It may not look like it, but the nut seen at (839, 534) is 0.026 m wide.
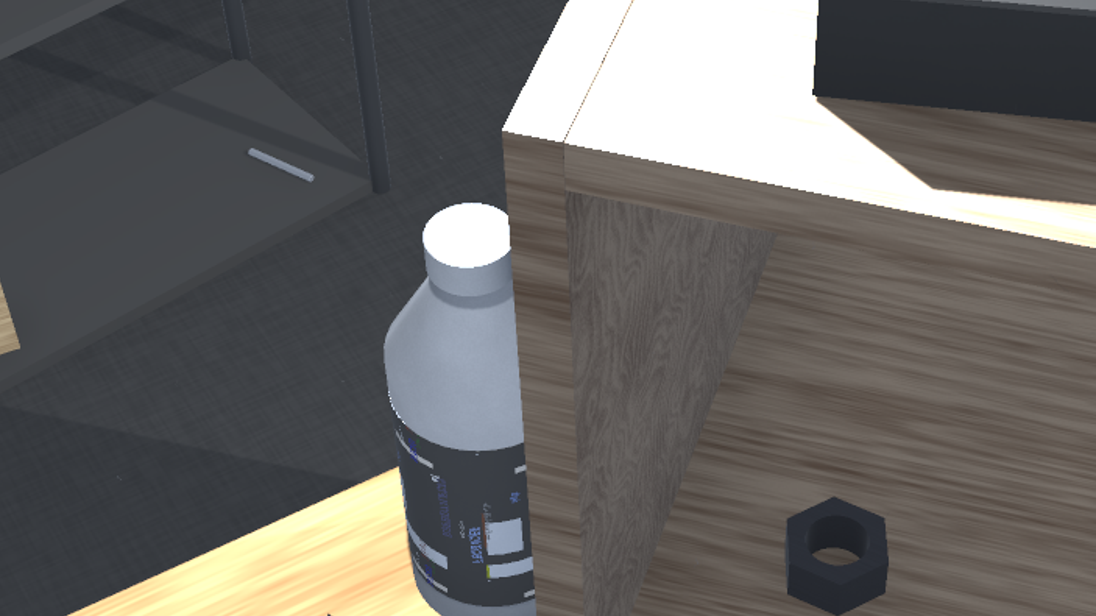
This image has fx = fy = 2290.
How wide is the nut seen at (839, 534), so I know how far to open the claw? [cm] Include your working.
Real span ≈ 2.6 cm (from the question)
So the width is 2.6 cm.
